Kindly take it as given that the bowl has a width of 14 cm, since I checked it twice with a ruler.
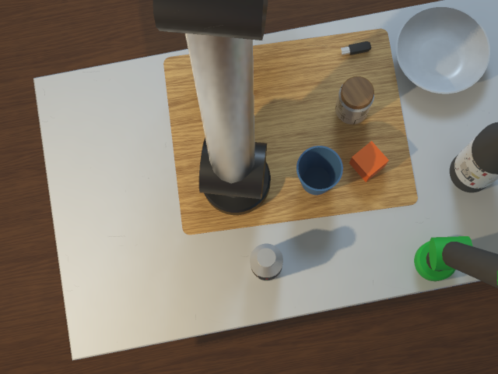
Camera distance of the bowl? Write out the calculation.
True span ≈ 14.0 cm (as stated)
Edge pixels: (396, 49), (489, 49)
Apparent span = 489 - 396 = 93 px
Focal length ≈ 750 px
Depth = focal length × true span / apparent span = 750 × 14.0 / 93 = 112.9 cm
